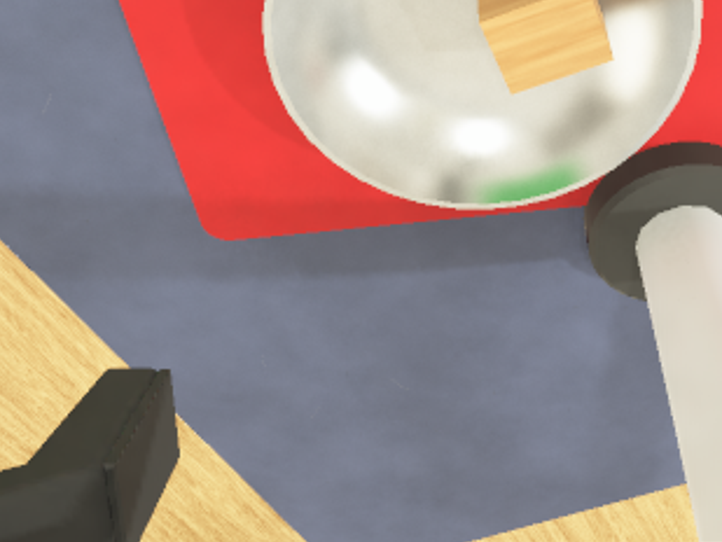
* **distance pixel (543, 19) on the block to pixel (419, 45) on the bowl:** 67mm
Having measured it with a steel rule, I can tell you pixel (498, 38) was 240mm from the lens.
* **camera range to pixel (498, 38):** 240mm
